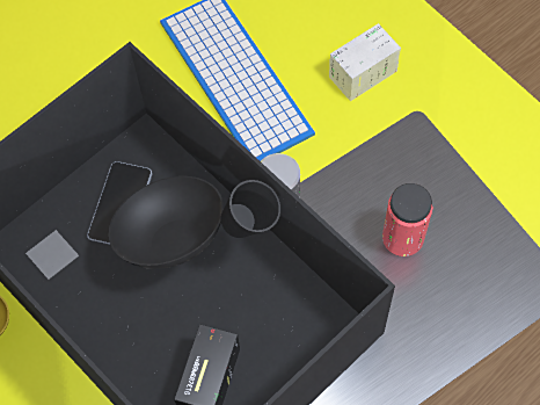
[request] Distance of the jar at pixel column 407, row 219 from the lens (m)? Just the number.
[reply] 1.68
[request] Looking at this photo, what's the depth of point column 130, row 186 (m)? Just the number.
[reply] 1.86
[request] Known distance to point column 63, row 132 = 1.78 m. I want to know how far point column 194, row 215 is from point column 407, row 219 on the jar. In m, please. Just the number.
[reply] 0.36
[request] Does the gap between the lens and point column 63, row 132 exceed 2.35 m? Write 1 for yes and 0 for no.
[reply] 0
